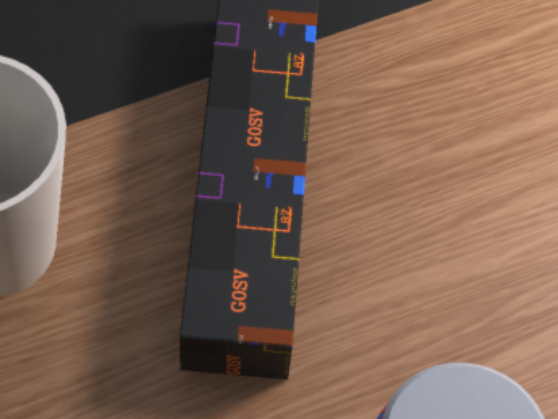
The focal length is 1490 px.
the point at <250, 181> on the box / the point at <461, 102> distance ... 5 inches
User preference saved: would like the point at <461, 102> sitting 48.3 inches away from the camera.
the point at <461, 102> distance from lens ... 27.9 inches
